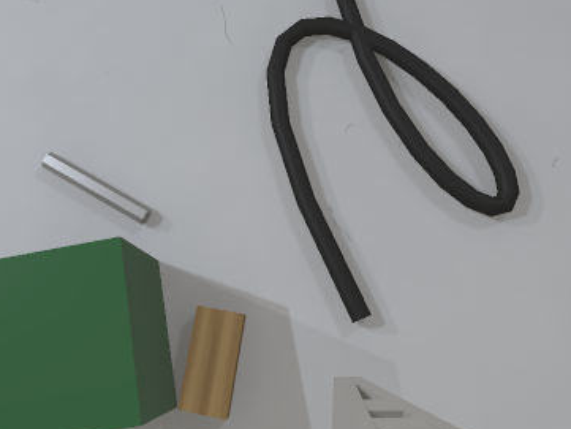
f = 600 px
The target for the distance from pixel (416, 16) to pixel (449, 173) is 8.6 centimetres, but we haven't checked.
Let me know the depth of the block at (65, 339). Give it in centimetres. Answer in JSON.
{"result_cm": 15.9}
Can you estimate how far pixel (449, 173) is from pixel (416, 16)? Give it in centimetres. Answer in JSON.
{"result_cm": 6.5}
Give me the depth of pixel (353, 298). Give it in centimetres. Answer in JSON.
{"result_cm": 20.3}
